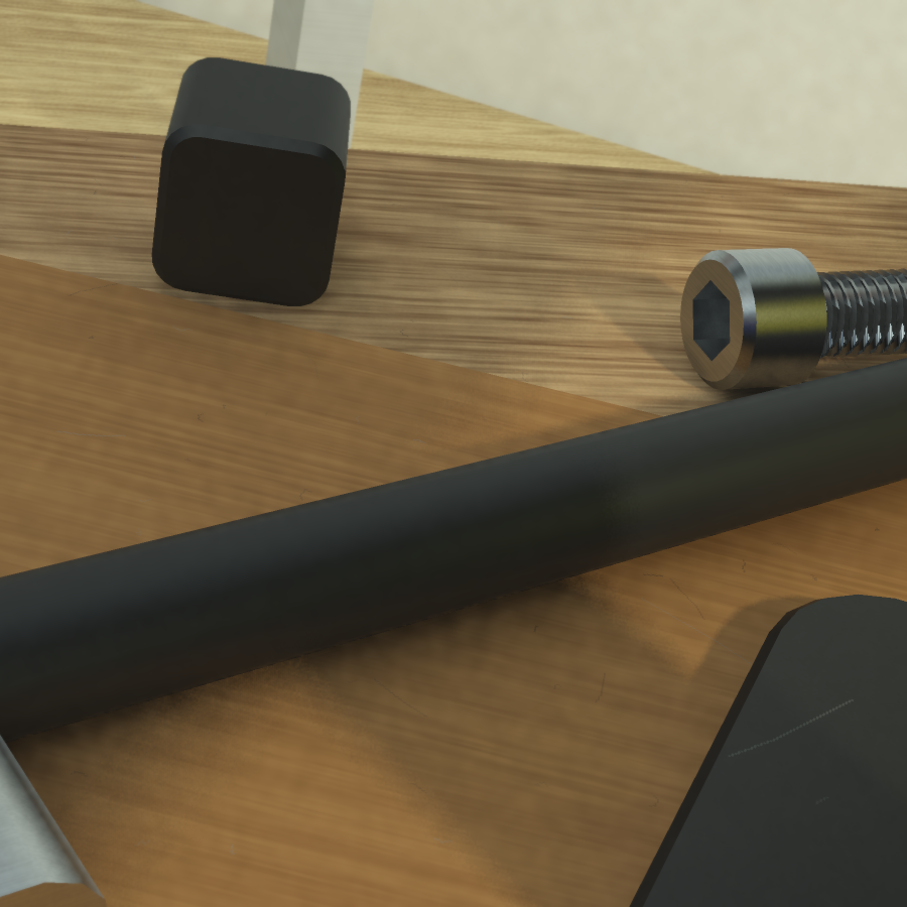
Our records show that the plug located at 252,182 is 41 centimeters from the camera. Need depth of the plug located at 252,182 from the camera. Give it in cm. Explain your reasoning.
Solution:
Distance from the camera = 41.0 cm (your figure)
So the depth is 41.0 cm.
